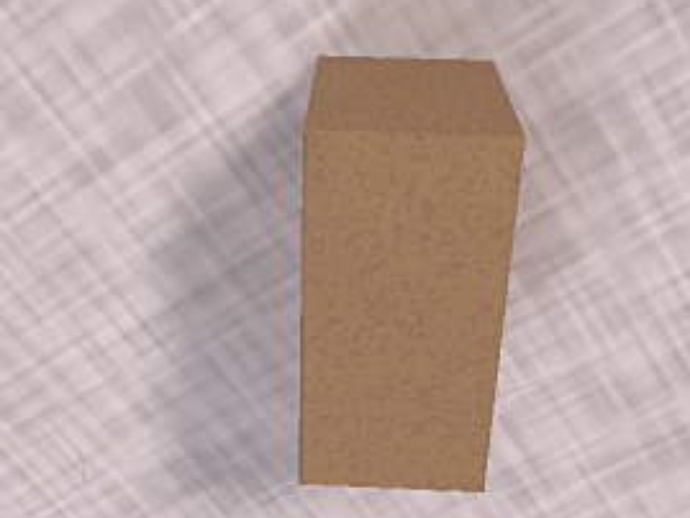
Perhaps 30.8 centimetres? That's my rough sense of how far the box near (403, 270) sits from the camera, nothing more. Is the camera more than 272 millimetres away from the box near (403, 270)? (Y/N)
N
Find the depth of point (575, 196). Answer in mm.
270
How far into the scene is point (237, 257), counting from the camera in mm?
280
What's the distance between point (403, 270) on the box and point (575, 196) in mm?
78
